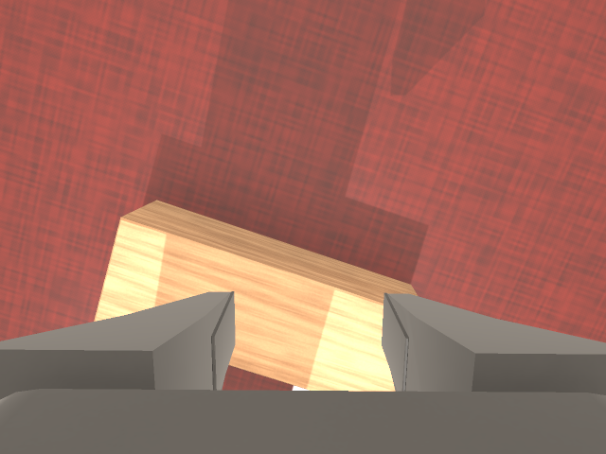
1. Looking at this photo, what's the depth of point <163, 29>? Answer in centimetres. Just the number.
21.8
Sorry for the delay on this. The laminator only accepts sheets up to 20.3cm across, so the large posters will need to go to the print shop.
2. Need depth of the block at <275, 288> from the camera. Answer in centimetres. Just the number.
19.6
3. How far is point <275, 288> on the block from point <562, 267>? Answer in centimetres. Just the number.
15.5
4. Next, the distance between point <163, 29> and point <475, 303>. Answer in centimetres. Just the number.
21
